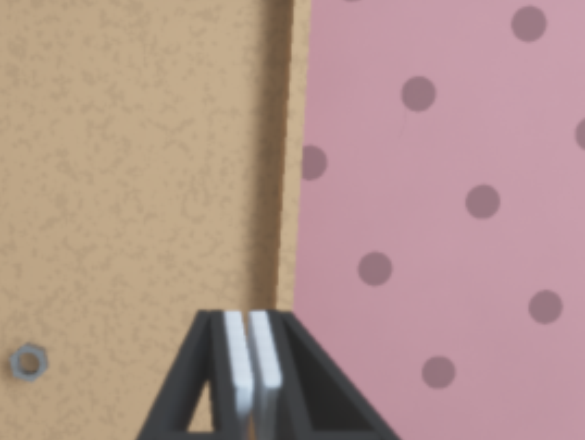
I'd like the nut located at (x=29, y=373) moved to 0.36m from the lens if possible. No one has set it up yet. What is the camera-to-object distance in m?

0.211m

